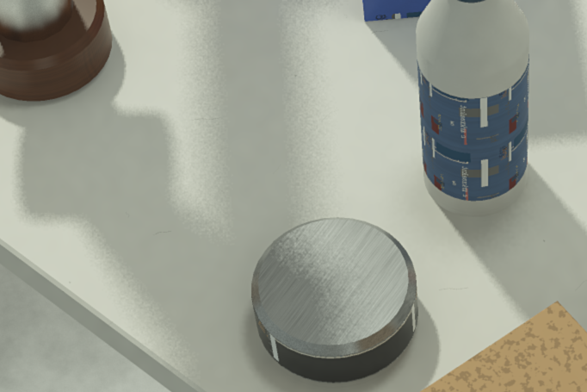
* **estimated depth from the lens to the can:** 109 centimeters.
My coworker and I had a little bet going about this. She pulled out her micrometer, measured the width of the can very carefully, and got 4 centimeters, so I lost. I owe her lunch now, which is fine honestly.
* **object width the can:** 4 centimeters.
